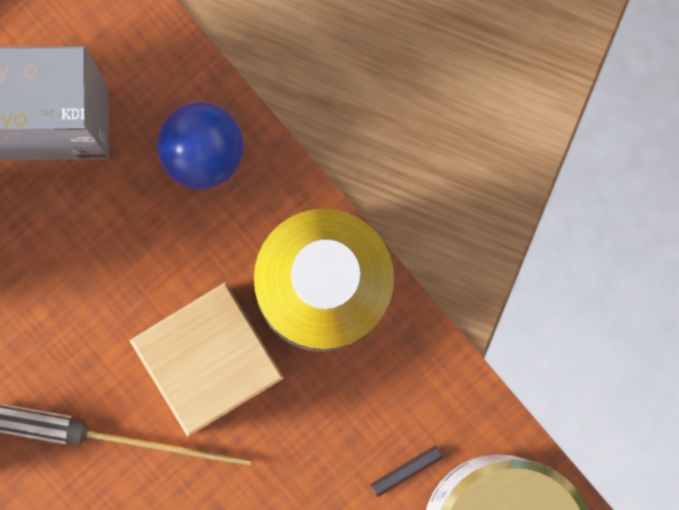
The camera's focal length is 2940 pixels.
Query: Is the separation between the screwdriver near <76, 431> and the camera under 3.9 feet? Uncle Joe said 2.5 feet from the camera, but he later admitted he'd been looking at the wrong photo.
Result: no
